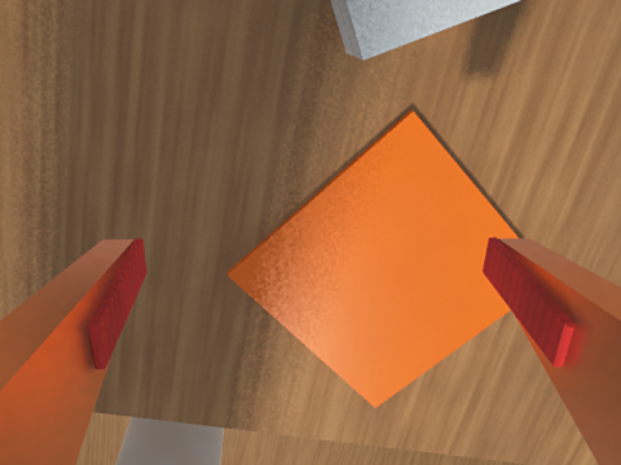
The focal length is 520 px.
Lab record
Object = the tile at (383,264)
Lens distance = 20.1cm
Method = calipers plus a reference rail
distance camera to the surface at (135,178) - 18.3cm.
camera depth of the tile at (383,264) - 20.1cm.
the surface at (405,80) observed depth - 17.9cm.
